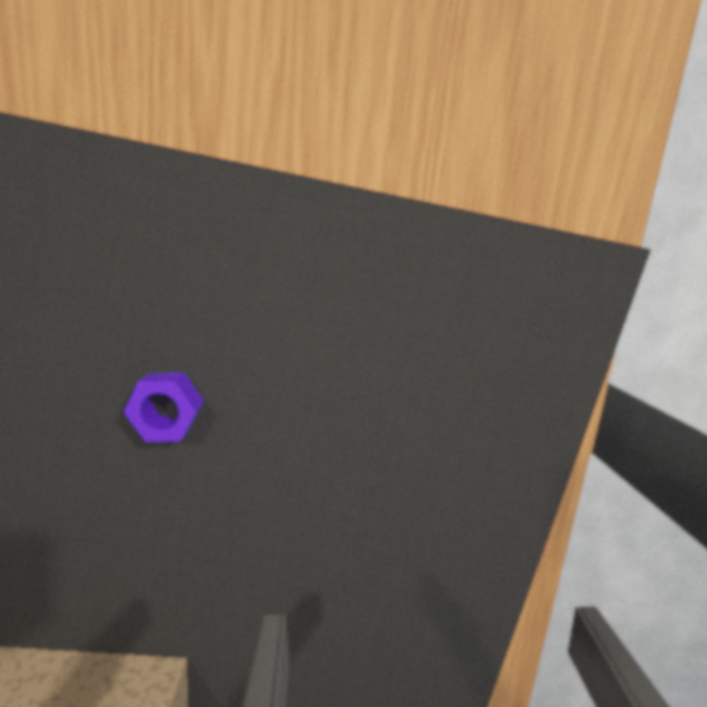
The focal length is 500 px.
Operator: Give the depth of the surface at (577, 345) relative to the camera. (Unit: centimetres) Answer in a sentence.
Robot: It's about 21.8 cm away.
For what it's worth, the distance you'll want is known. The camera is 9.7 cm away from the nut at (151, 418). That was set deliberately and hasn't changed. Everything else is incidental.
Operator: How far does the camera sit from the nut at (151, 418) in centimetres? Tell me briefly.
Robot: 9.7 cm, going by the figure you gave.
